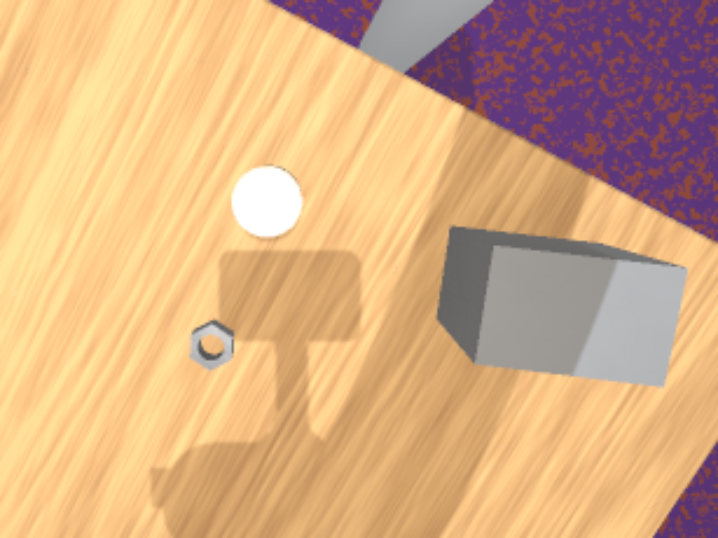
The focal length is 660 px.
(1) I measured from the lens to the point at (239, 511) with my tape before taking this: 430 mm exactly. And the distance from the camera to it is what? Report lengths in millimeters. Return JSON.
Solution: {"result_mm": 430}
